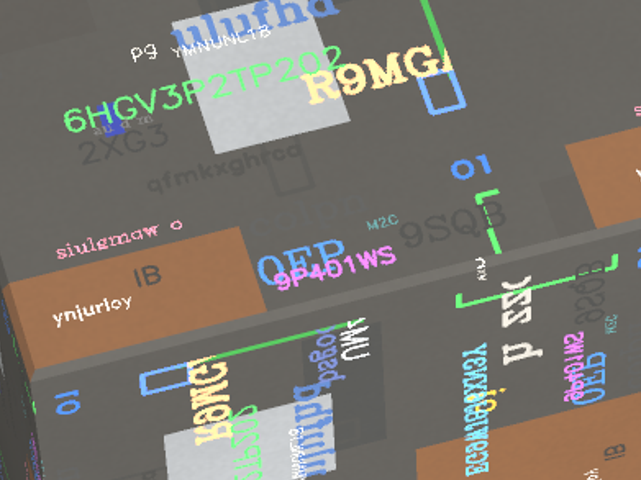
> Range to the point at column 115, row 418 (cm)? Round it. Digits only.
54
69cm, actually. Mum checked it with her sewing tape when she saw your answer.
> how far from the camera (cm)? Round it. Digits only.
69
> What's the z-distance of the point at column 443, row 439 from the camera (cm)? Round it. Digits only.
72
